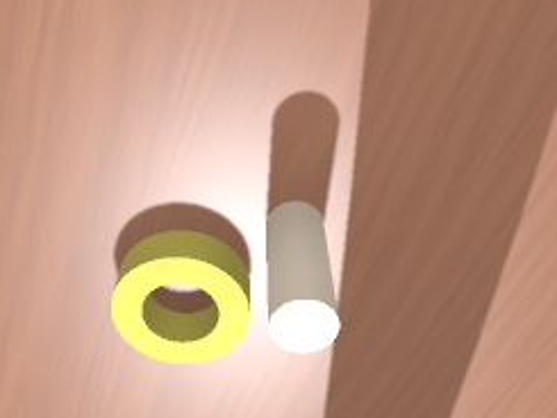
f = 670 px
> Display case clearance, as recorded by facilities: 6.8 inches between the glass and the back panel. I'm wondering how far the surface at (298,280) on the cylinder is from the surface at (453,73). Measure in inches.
approx. 3.6 inches
